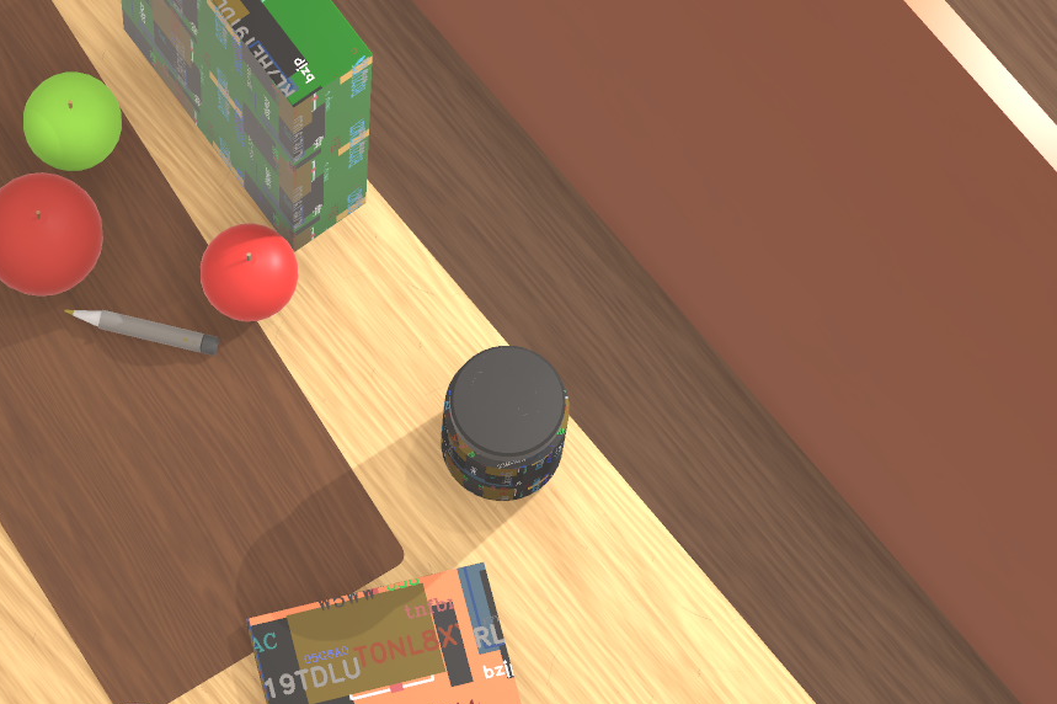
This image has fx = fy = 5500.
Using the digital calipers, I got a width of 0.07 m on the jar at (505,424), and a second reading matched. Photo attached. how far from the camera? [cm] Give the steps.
Real span ≈ 7.0 cm, as given
Edges: (443, 413), (565, 433)
Span in pixels = √((565 − 443)² + (433 − 413)²) = 124 px
Distance from the camera = focal length × real span ÷ span in pixels = 5500 × 7.0 ÷ 124 = 310.5 cm
